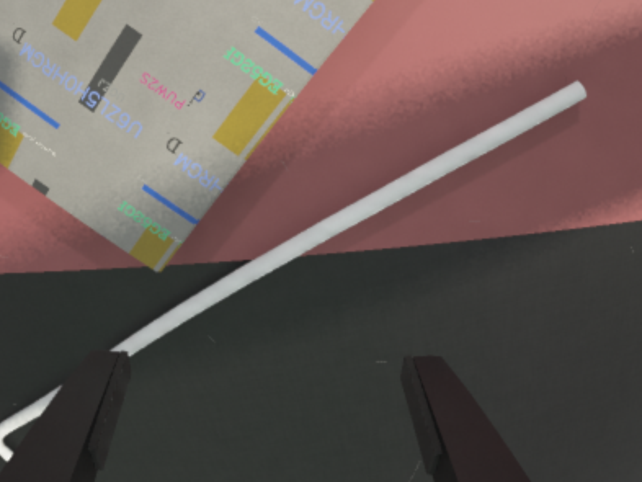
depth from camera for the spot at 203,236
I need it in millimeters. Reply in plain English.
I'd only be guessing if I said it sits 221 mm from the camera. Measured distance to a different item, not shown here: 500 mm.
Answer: It's 185 mm away.
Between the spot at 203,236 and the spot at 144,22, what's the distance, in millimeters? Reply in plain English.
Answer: Close to 77 mm.
